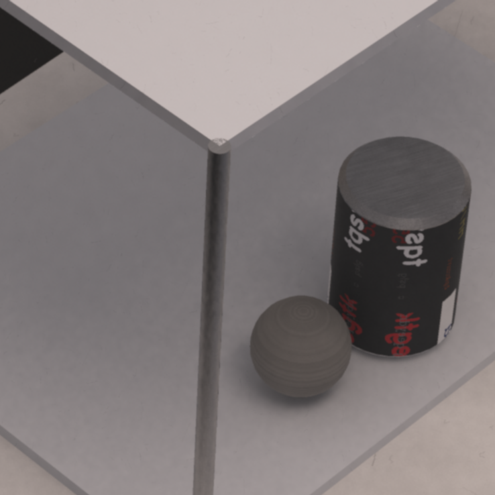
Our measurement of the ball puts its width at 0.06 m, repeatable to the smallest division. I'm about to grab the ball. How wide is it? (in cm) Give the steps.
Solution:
True size = 6.0 cm (from the question)
There's nothing to calculate: the width is 6.0 cm.
